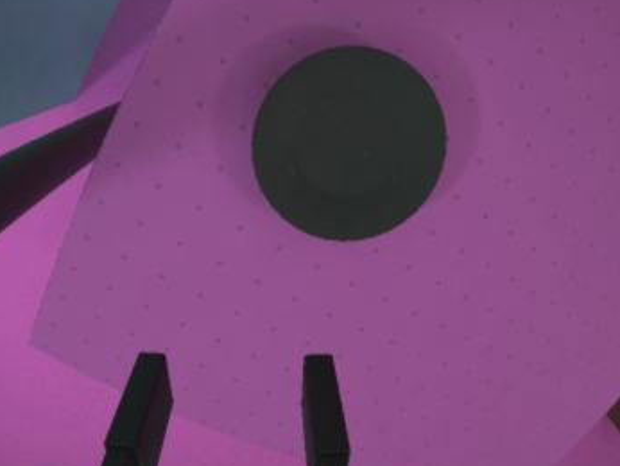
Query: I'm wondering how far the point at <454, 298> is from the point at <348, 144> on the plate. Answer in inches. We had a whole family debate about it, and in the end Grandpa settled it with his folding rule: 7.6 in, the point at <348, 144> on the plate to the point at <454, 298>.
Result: I get 7.6 in.
